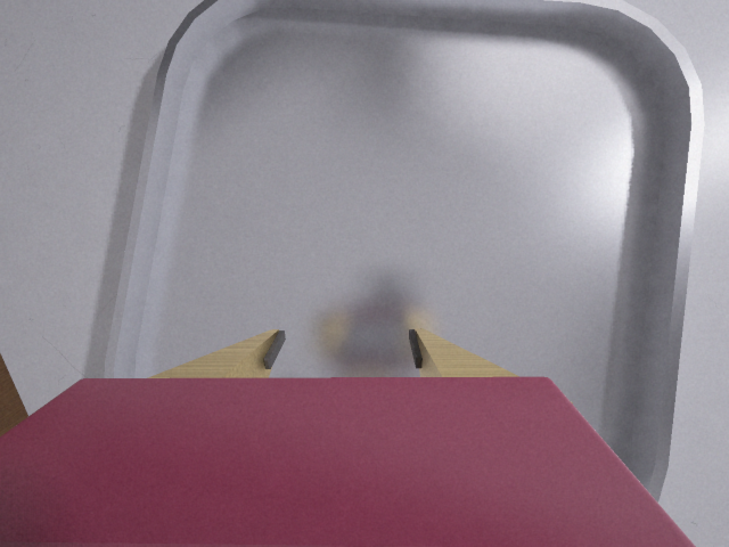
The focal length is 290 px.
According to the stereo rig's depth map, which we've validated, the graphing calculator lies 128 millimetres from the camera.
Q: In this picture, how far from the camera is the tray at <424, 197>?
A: 152 millimetres
